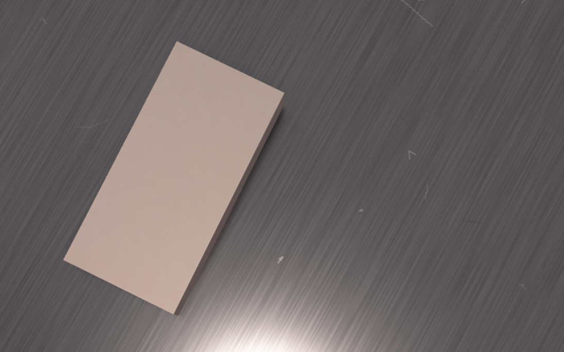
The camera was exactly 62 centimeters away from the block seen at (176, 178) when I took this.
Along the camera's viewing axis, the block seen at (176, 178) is 62 centimeters out.
